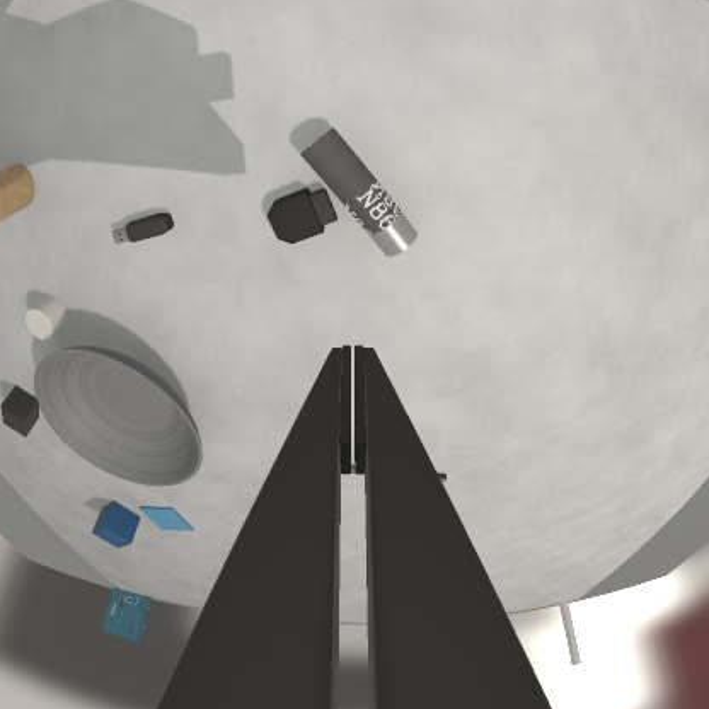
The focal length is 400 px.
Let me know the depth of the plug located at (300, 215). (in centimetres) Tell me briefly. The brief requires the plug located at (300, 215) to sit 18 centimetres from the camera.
19.3 cm, roughly.

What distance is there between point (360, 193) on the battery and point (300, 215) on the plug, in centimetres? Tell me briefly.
~3.4 cm

